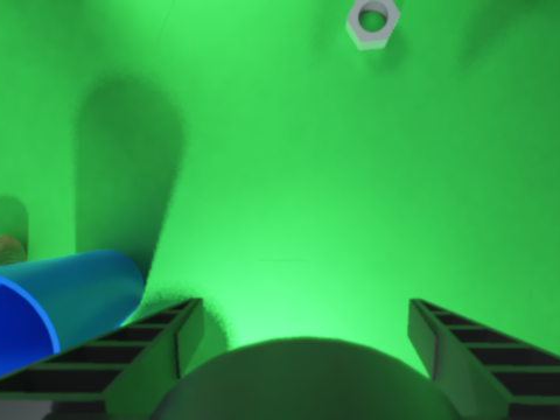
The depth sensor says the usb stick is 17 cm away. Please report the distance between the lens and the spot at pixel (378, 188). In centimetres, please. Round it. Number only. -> 21
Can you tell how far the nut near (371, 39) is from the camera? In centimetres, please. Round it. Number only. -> 19
